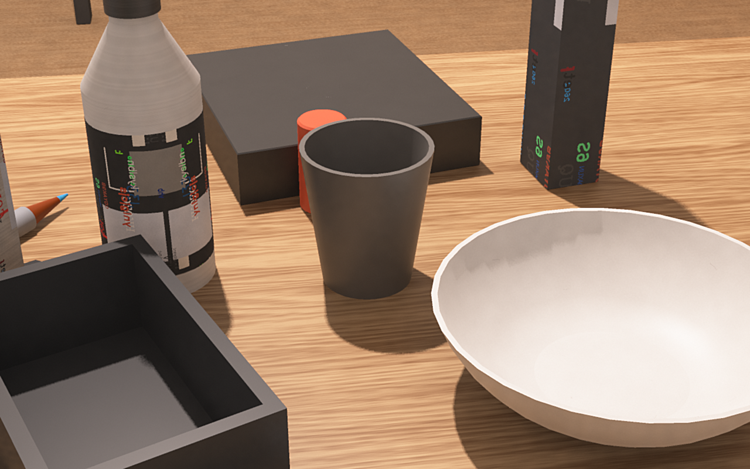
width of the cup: 6.6 cm.
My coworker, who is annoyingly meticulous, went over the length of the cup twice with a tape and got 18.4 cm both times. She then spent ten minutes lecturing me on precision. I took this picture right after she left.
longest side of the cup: 18.4 cm.
